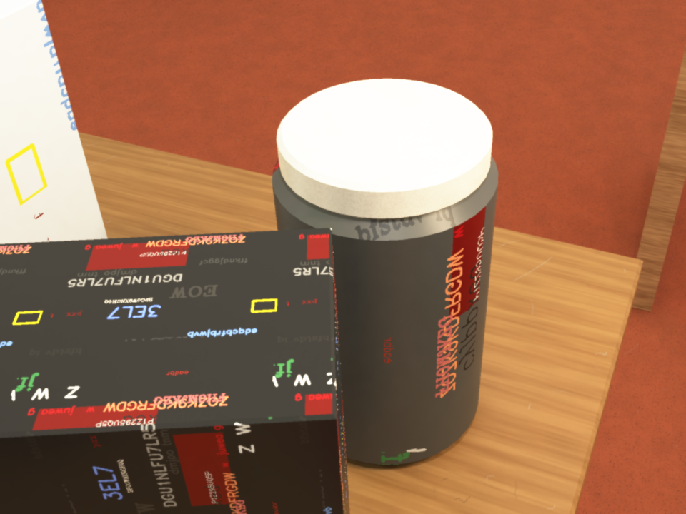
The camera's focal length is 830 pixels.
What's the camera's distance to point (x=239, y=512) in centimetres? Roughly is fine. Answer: 19cm
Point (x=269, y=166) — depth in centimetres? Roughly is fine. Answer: 173cm
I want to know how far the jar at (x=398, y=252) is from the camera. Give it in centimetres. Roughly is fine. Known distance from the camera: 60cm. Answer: 60cm
